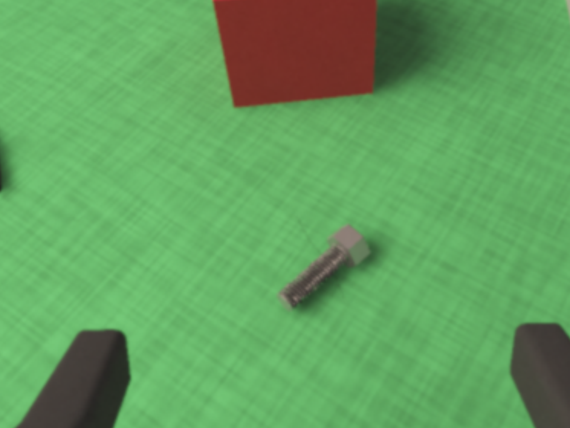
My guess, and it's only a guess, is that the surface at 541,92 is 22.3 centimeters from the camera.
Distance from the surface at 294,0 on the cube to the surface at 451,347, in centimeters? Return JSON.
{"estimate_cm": 12.9}
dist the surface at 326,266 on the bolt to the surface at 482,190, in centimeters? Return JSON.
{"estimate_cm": 6.9}
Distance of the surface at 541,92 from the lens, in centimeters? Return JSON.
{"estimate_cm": 27}
